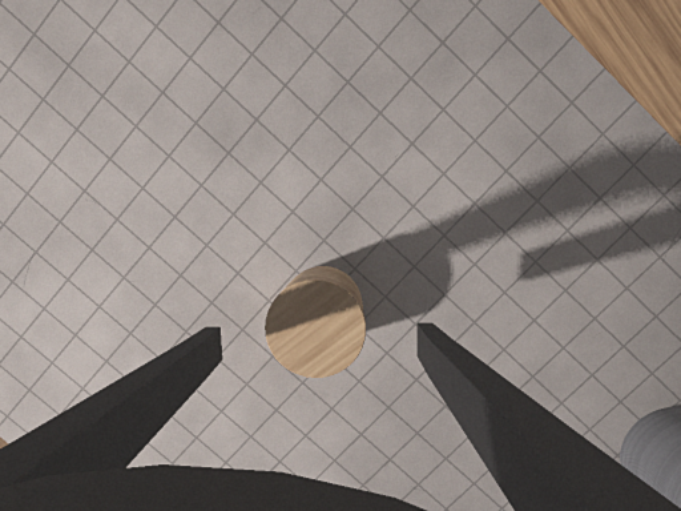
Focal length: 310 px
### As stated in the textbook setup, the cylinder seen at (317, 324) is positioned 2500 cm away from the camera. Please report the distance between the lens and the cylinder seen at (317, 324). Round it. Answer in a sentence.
About 14 cm, going by the photo. Is 2500 cm a typo?

